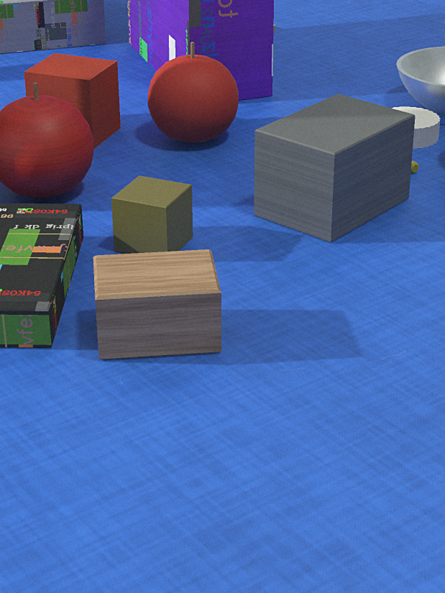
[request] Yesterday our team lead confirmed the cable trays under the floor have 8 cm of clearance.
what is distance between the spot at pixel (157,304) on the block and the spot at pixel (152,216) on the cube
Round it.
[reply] 10 cm
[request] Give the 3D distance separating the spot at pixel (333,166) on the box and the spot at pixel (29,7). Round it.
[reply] 41 cm
